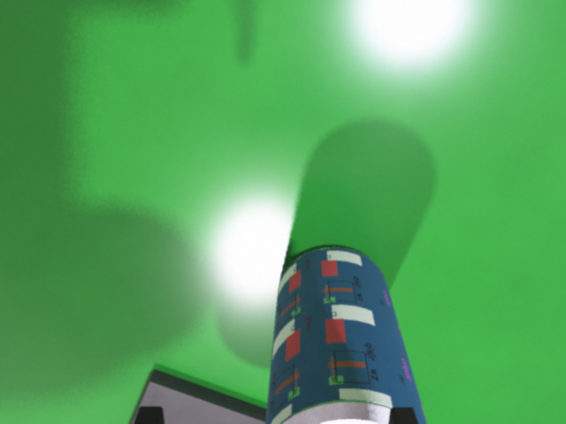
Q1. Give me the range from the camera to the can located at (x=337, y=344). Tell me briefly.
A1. Looks like 7.6 inches.

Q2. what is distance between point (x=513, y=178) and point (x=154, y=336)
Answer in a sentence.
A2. I'd say 9.3 inches.

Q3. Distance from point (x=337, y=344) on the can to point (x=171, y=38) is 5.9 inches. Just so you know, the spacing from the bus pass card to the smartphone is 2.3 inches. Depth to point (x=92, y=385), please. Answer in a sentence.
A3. It's 11.8 inches away.

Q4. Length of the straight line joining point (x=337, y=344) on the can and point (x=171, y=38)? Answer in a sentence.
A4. That's given as 5.9 inches.

